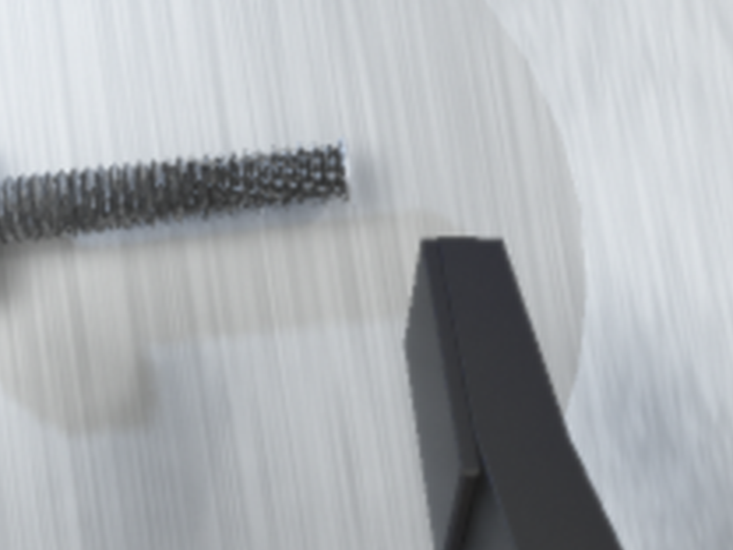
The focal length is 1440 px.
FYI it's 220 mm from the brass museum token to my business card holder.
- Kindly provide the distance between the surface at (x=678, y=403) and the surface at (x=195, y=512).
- 83 mm
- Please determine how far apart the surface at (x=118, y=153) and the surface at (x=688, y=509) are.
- 113 mm
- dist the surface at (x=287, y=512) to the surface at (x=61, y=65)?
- 88 mm
